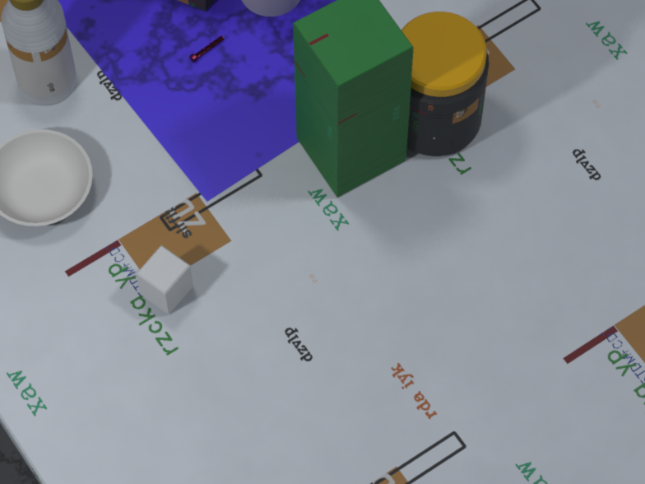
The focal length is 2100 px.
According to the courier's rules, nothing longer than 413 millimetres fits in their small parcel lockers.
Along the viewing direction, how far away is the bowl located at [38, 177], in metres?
Around 1.8 metres.

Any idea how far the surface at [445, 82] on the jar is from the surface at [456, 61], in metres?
Around 0.02 metres.

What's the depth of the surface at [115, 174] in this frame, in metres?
Around 1.8 metres.

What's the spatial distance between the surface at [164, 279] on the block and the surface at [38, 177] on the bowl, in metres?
Around 0.17 metres.

